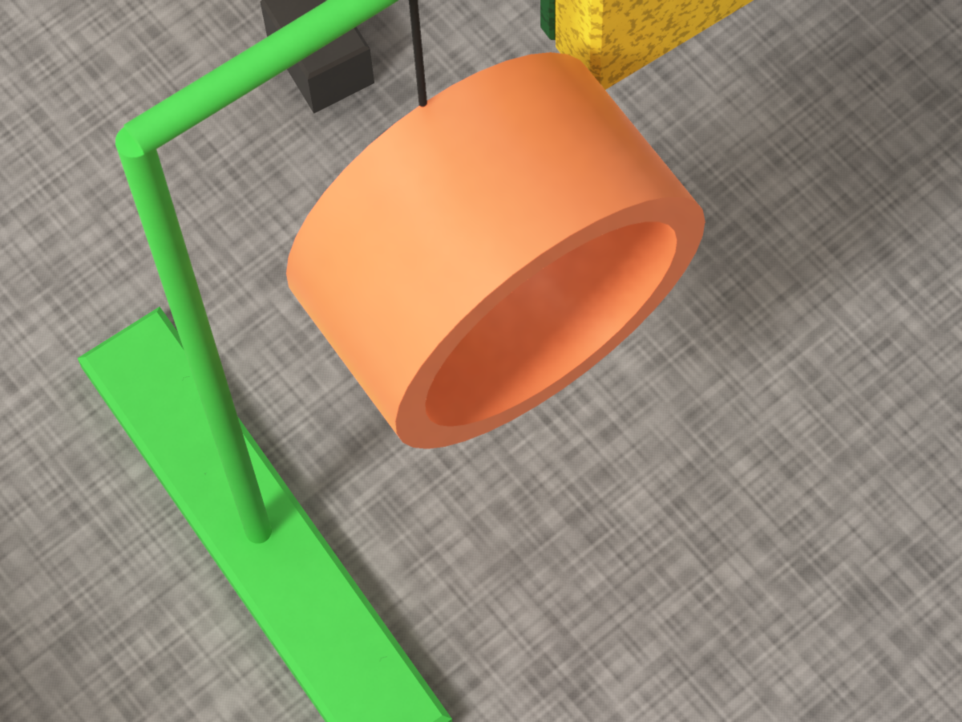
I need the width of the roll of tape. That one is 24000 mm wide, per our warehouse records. I think there's been a mix-up: it looks like 91 mm, not 24000 mm.
